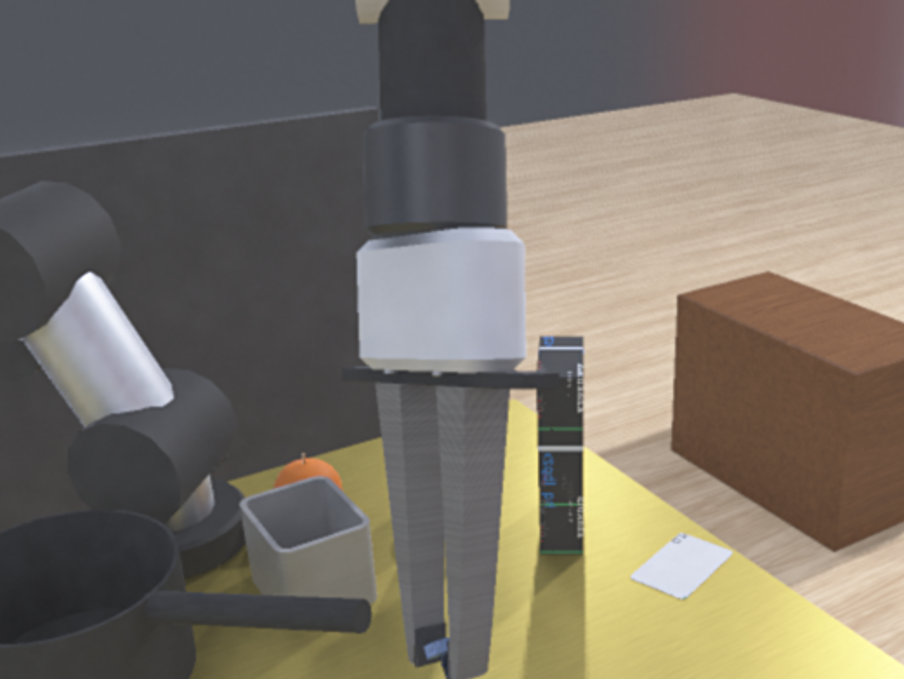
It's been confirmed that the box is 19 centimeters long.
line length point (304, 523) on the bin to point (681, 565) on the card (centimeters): 33
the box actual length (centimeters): 19
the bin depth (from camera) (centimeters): 93
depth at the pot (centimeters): 72
